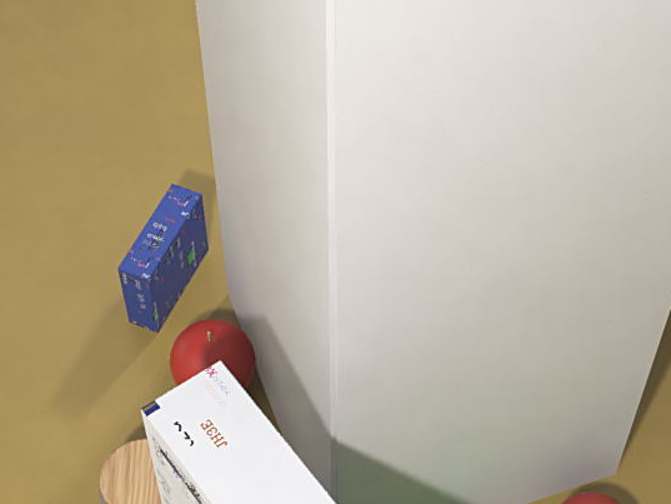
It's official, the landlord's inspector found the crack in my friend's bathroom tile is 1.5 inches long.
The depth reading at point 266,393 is 44.7 inches.
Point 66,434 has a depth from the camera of 44 inches.
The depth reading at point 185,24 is 53.9 inches.
